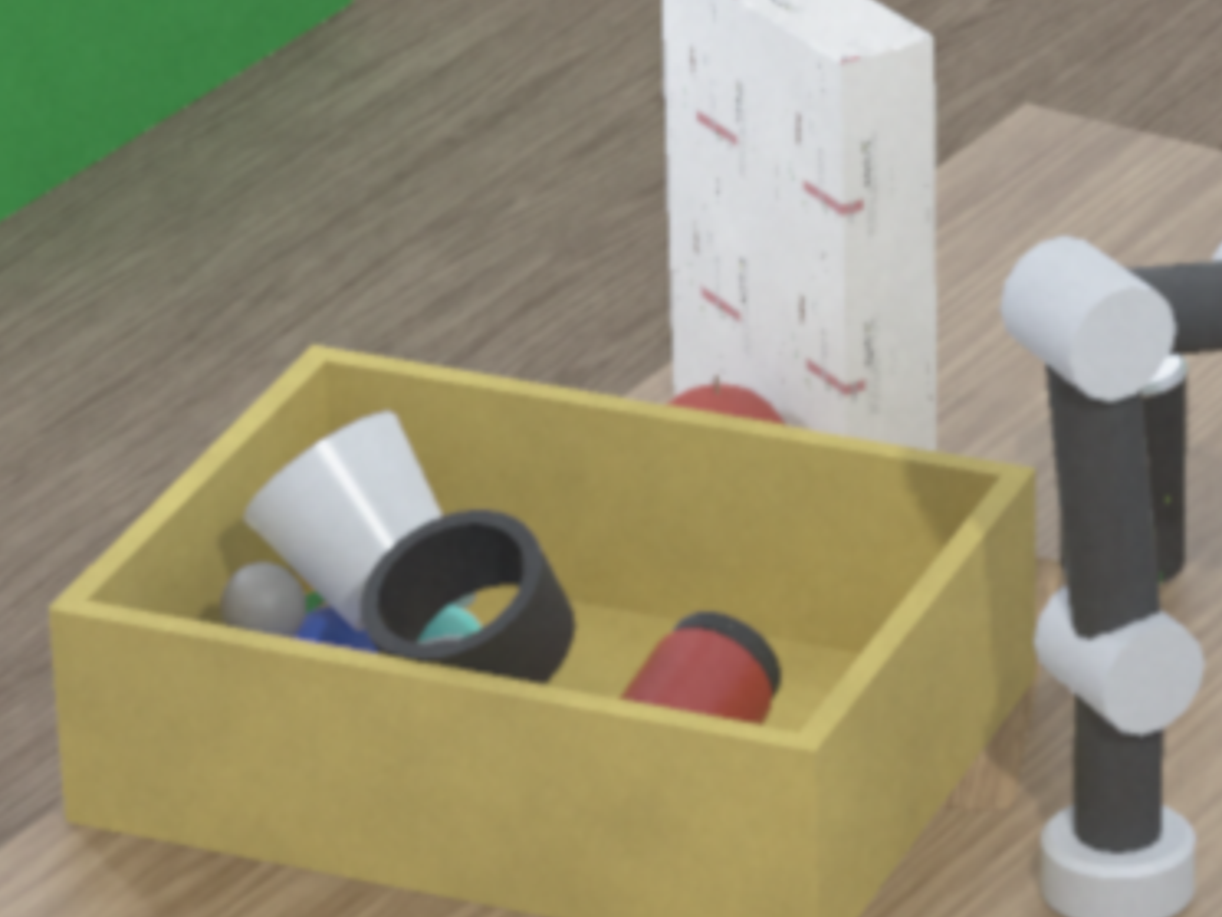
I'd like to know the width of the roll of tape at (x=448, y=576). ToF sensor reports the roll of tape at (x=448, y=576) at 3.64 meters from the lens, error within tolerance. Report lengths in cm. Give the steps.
Depth ≈ 364.0 cm (your figure)
Endpoints: (372, 571), (570, 607)
Apparent size = sqrt((570 - 372)^2 + (607 - 571)^2) = 201 px
Focal length ≈ 7000 px
True size = depth * apparent size / focal length = 364.0 * 201 / 7000 = 10.5 cm
